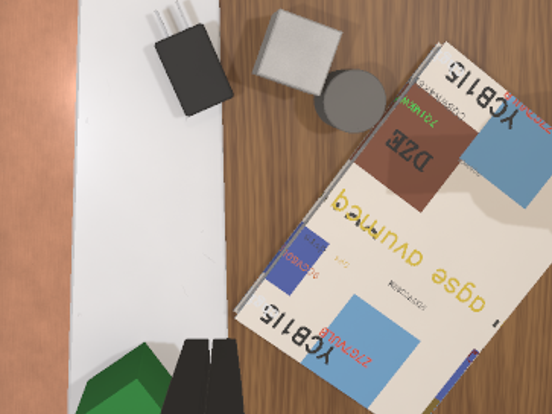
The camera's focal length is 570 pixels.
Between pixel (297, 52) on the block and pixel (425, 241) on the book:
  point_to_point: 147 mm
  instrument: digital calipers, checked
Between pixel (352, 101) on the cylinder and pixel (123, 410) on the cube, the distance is 220 mm.
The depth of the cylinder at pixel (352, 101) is 325 mm.
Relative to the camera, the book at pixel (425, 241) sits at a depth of 370 mm.
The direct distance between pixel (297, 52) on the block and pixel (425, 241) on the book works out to 147 mm.
